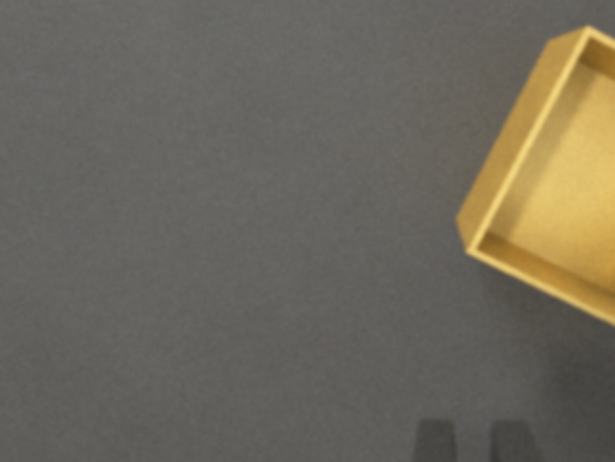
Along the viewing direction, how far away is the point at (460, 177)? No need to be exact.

around 30 centimetres

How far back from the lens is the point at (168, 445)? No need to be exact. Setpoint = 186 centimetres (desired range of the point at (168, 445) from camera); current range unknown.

around 35 centimetres

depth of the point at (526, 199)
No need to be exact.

around 29 centimetres

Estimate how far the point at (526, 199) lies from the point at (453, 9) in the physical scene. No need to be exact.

around 9 centimetres

